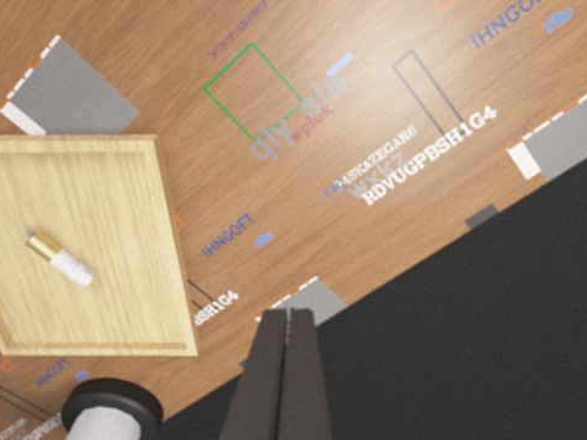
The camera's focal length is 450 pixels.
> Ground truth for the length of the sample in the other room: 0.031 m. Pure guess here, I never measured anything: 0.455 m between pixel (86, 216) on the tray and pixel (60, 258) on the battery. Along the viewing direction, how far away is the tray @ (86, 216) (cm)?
32.8 cm
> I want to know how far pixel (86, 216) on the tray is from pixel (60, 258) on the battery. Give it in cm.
3.7 cm
